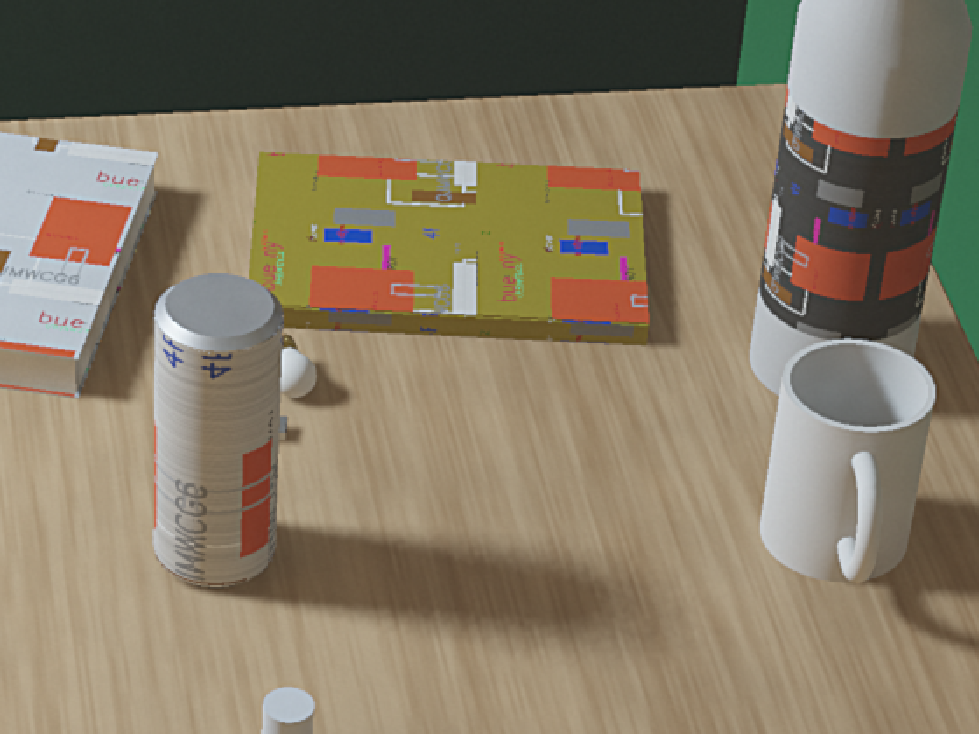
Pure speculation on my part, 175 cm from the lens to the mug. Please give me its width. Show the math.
Depth ≈ 150.5 cm
Opposite edges: (773, 447), (919, 474)
Size in pixels = sqrt((919 - 773)^2 + (474 - 447)^2) = 148 px
Focal length ≈ 3500 px
Actual size = depth * size in pixels / focal length = 150.5 * 148 / 3500 = 6.4 cm
